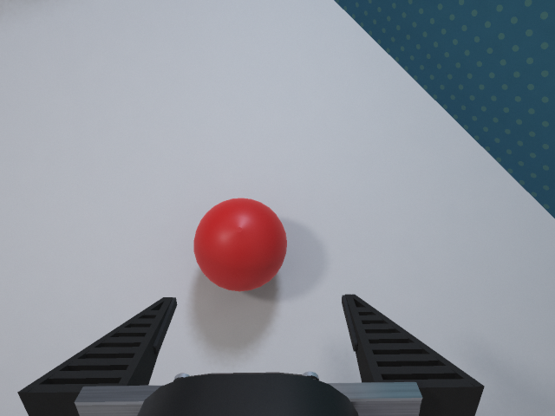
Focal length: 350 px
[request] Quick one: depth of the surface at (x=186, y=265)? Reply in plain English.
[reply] Approximately 28.2 cm.
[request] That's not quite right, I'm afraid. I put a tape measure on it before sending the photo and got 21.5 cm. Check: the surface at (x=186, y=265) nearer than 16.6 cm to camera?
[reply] no
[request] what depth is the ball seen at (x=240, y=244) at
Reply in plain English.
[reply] It's 17.1 cm away.
